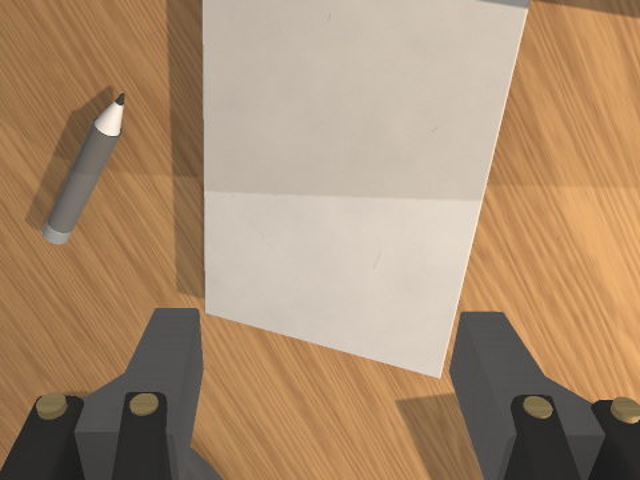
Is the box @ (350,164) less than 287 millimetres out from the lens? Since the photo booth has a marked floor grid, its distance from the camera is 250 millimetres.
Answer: yes
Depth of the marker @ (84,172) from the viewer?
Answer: 298 millimetres
